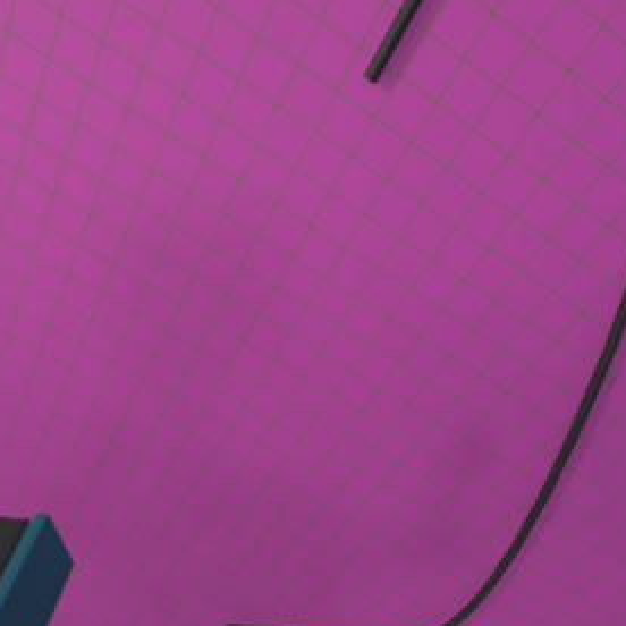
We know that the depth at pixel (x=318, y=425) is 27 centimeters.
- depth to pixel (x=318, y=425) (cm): 27
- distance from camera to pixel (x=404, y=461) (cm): 27
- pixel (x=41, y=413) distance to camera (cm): 30
